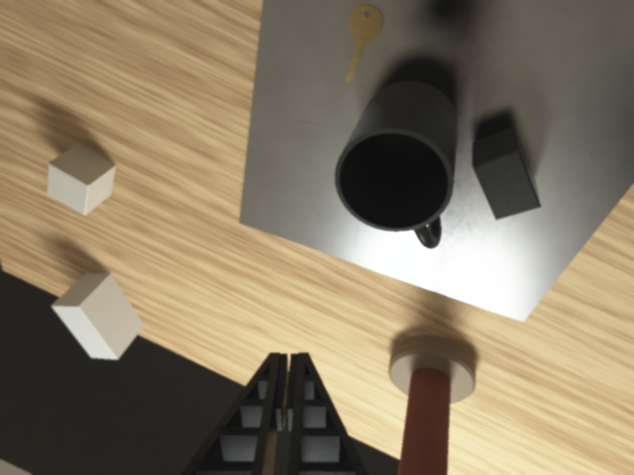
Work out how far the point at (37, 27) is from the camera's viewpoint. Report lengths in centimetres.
around 36.7 centimetres

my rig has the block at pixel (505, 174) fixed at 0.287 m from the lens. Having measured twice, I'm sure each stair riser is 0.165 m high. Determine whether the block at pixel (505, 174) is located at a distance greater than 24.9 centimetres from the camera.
yes

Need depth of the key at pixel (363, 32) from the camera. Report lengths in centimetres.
around 29.5 centimetres

